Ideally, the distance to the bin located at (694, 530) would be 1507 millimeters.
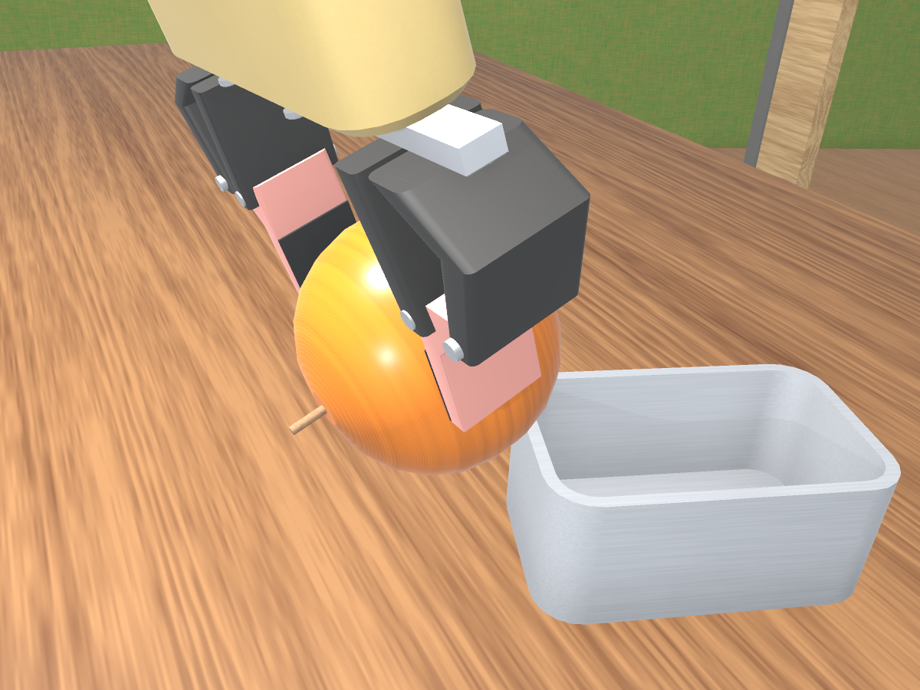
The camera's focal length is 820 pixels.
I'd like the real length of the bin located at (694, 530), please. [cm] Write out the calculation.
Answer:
Depth ~ 35.1 cm
Edge pixels: (507, 500), (895, 485)
Size in pixels = sqrt((895 - 507)**2 + (500 - 485)**2) = 388 px
True size = depth * size in pixels / focal length = 35.1 * 388 / 820 = 16.6 cm
